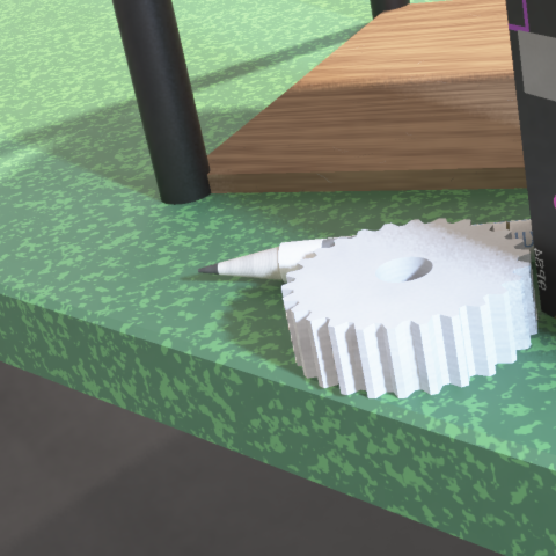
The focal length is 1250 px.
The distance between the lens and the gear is 26 cm.
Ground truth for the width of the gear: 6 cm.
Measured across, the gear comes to 6 cm.
